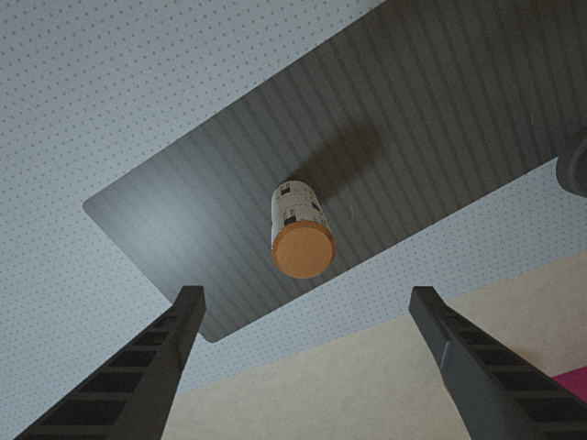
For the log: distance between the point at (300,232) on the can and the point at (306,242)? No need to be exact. 1 cm
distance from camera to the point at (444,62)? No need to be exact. 33 cm
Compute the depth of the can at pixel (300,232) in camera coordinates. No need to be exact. 25 cm
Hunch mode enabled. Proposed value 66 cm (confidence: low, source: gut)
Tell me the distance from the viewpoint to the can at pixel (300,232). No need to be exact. 25 cm
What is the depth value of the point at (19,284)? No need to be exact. 39 cm
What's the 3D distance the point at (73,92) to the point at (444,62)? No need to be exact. 38 cm
